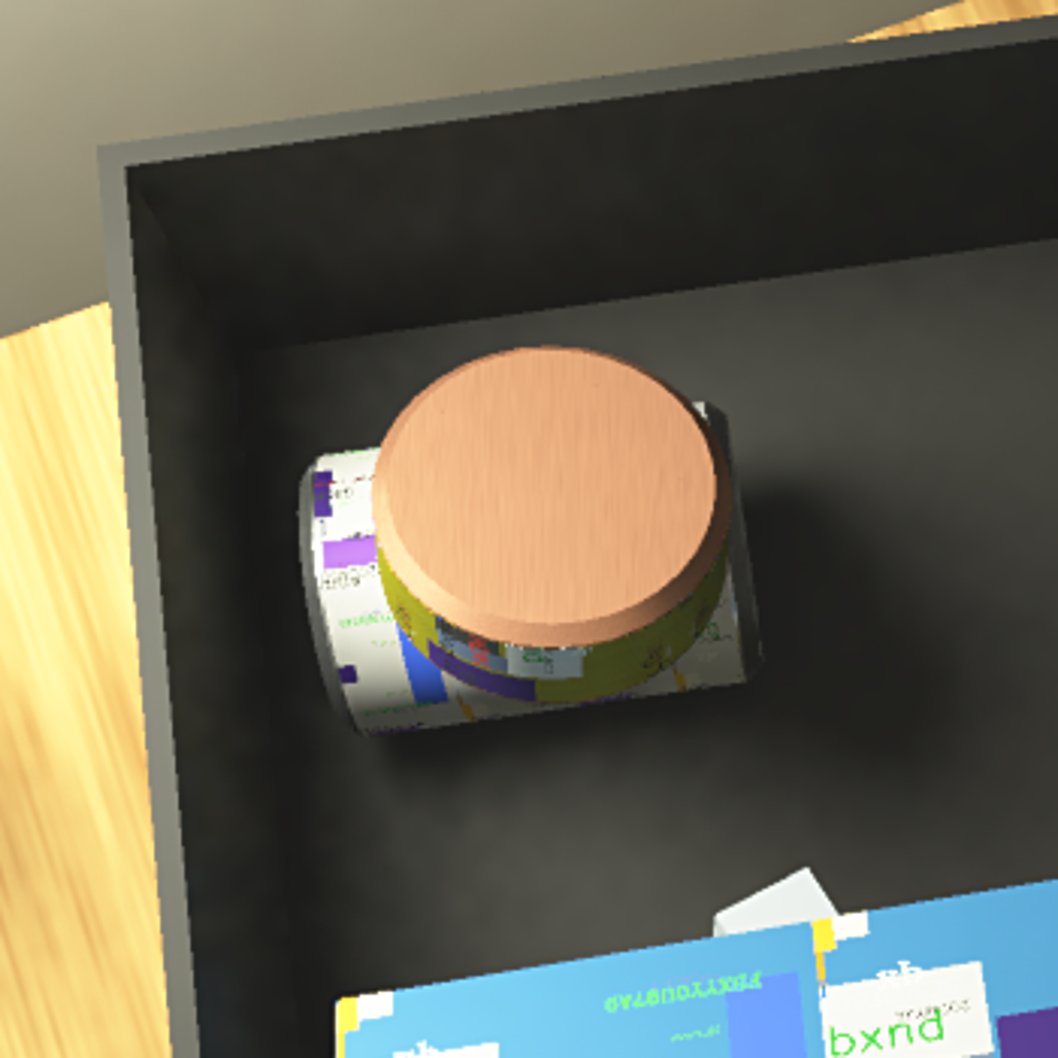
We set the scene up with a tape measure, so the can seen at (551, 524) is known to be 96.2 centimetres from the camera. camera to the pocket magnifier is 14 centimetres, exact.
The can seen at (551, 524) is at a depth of 96.2 centimetres.
